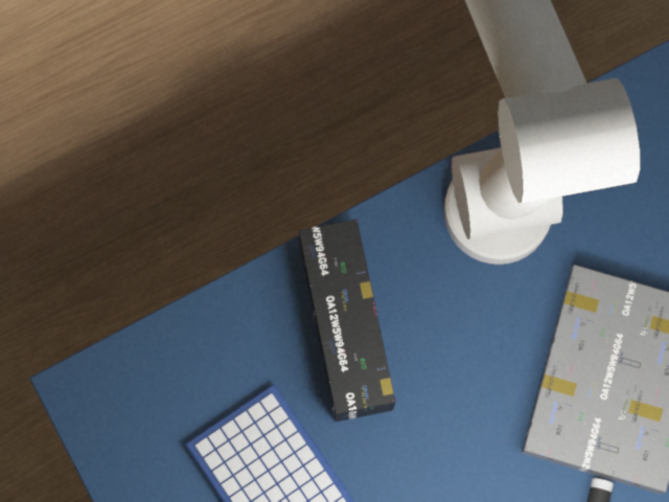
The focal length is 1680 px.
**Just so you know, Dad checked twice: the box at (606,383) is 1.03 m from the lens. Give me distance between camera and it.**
1.03 m.

